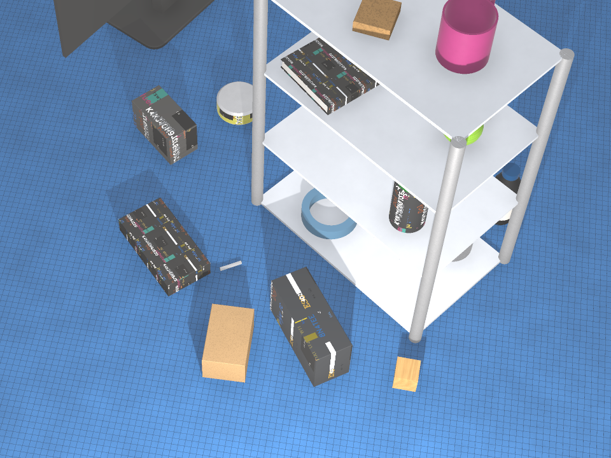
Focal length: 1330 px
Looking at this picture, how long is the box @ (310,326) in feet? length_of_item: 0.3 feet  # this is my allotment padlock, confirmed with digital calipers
Around 0.6 feet
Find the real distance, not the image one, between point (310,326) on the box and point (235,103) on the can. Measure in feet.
Around 1.8 feet
